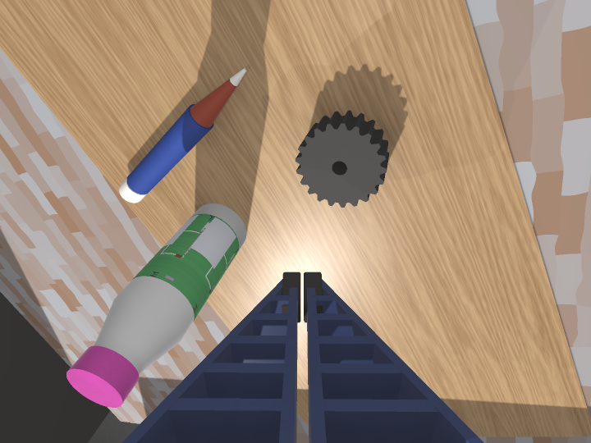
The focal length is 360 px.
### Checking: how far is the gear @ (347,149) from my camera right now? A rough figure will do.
20 centimetres.

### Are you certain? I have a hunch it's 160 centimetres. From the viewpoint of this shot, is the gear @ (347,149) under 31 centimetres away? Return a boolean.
True

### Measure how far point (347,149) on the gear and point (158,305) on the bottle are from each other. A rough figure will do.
13 centimetres.

